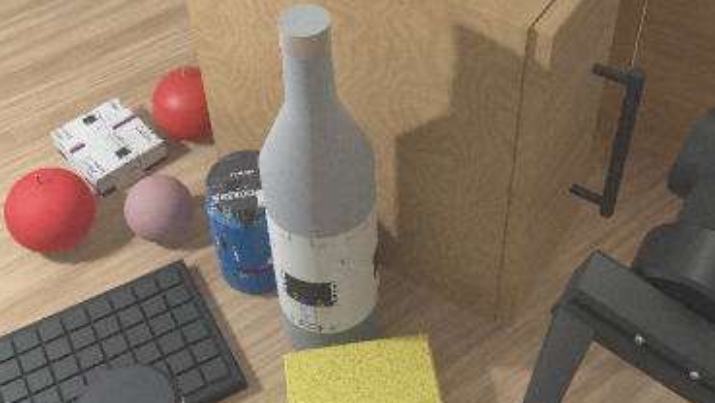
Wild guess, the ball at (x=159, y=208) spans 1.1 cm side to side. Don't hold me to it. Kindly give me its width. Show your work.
Distance ≈ 78.8 cm
Edge pixels: (124, 208), (192, 208)
Apparent size = 192 - 124 = 68 px
Focal length ≈ 960 px
True size = distance × apparent size / focal length = 78.8 × 68 / 960 = 5.6 cm
